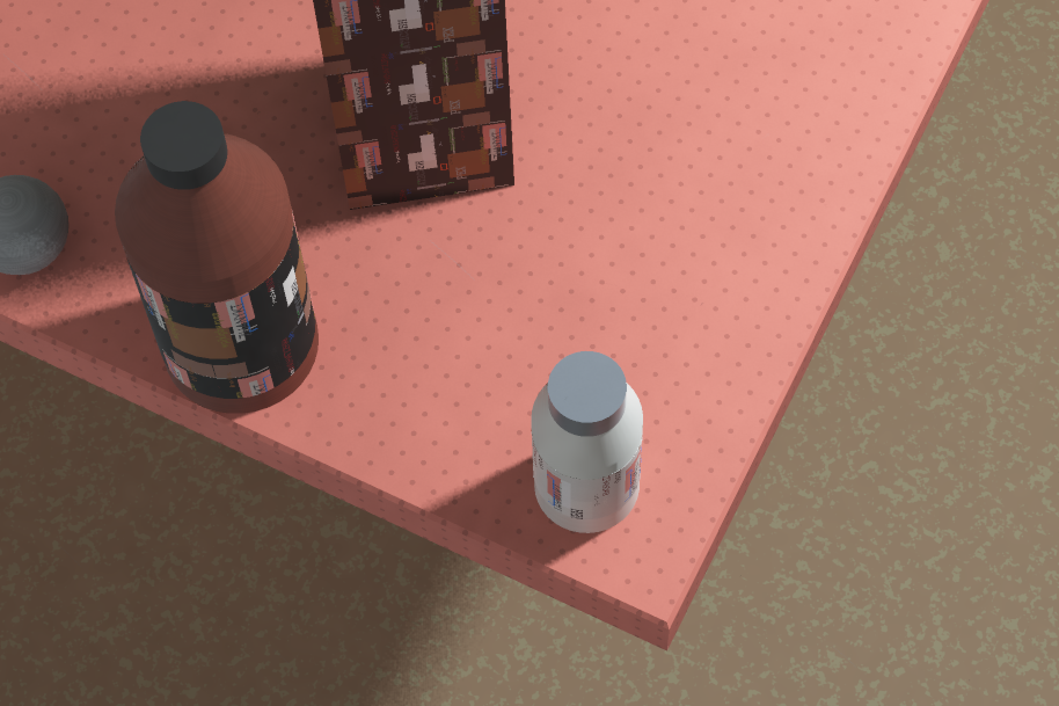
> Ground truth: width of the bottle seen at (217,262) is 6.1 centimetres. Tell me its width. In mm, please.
61 millimetres
